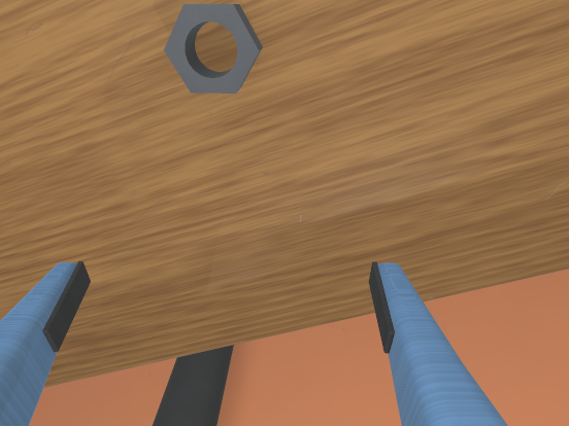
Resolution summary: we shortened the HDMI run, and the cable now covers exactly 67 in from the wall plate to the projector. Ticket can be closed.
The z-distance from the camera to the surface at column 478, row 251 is 10 in.
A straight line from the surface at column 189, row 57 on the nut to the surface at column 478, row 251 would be 8 in long.
